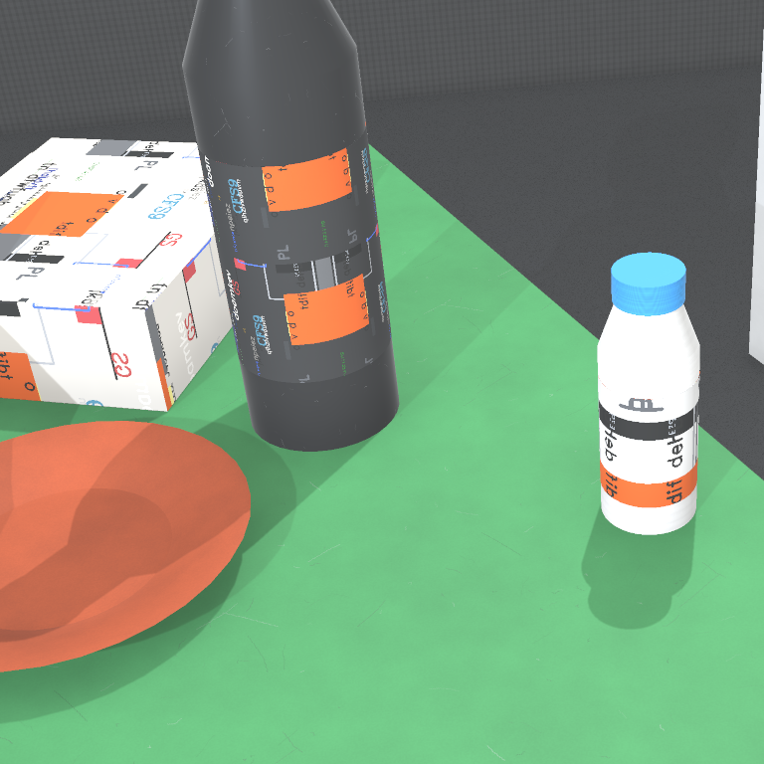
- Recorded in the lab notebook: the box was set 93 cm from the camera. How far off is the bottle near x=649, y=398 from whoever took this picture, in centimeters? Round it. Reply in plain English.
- The distance between the lens and the bottle near x=649, y=398 is 74 cm.
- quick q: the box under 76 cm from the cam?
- Nope
